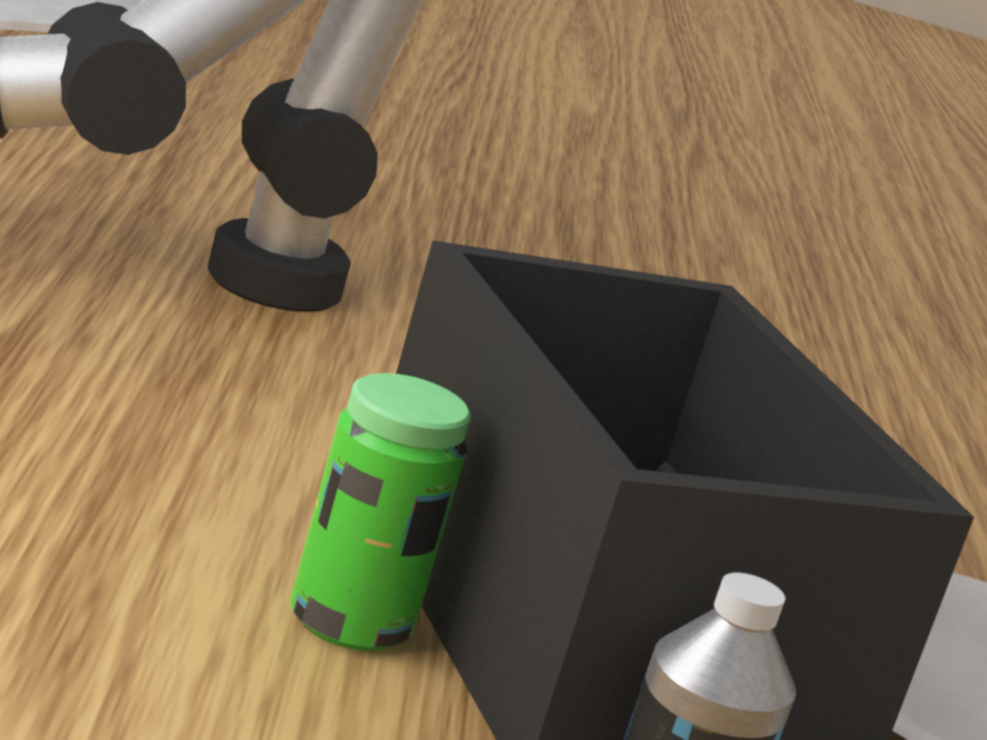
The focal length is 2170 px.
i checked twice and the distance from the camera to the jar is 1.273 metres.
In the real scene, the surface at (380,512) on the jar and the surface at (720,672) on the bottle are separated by 0.248 metres, point to point.
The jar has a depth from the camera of 1.273 metres.
